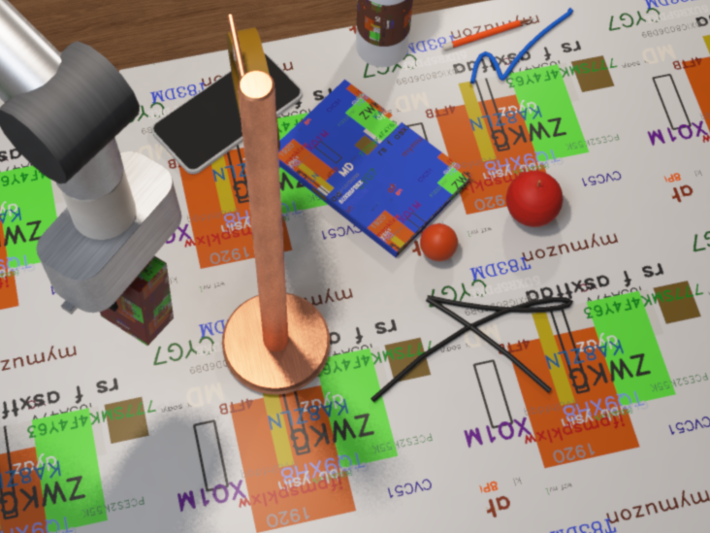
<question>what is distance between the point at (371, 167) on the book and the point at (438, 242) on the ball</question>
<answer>~125 mm</answer>
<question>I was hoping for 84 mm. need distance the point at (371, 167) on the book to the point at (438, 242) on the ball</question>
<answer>~125 mm</answer>
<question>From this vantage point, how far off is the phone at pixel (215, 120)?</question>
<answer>~1513 mm</answer>
